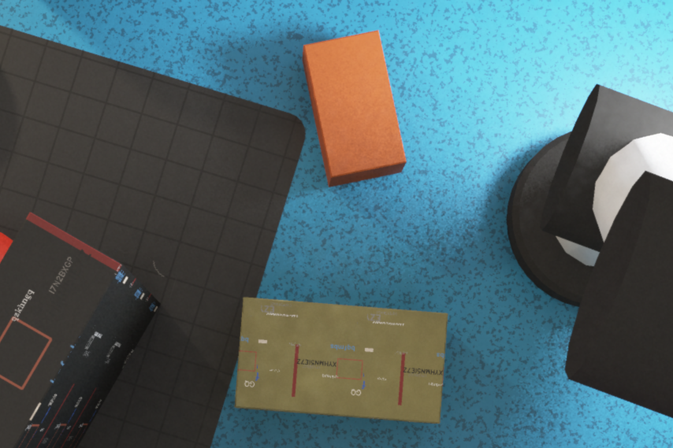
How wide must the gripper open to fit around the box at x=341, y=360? 6.7 centimetres
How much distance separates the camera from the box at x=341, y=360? 109 centimetres
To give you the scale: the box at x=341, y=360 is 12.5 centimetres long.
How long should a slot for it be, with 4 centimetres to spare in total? 16.5 centimetres
